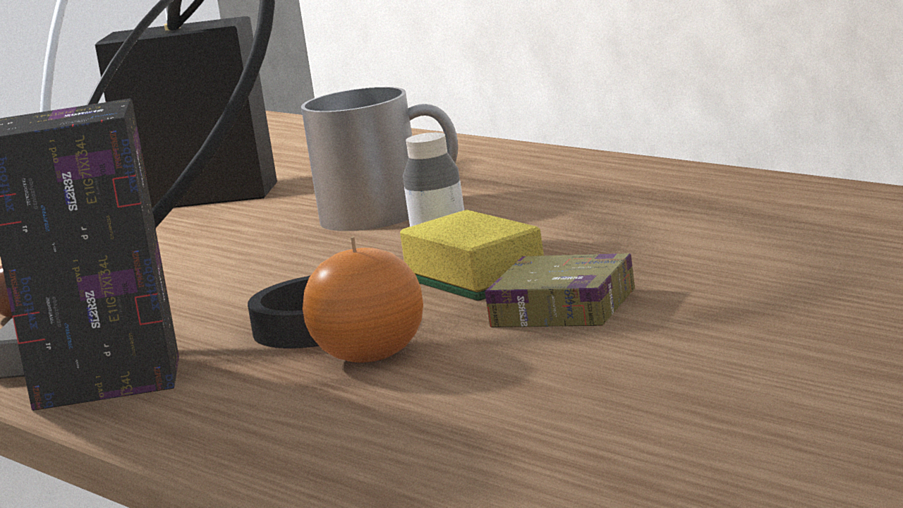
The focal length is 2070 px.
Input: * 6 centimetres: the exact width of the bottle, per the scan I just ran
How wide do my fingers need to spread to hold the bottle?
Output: 6 centimetres wide.
